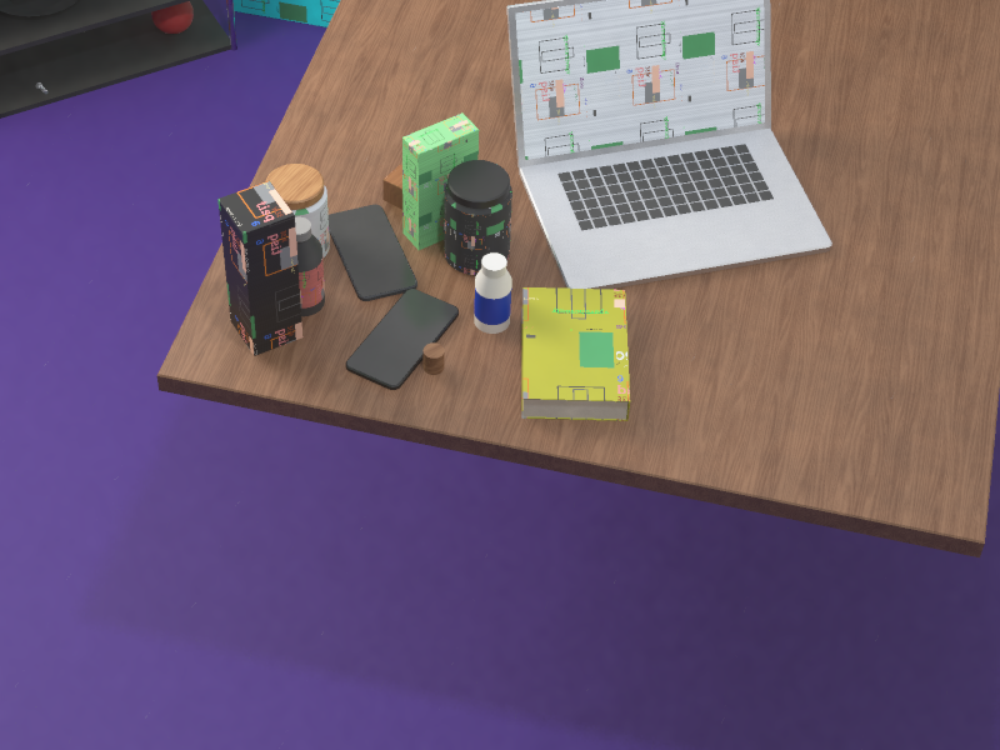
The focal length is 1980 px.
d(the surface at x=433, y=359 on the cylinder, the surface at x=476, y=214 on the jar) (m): 0.2
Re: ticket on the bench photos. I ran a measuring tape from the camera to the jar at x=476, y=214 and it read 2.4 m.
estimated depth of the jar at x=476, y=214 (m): 2.4
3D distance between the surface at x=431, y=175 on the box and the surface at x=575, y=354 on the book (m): 0.3
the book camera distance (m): 2.4
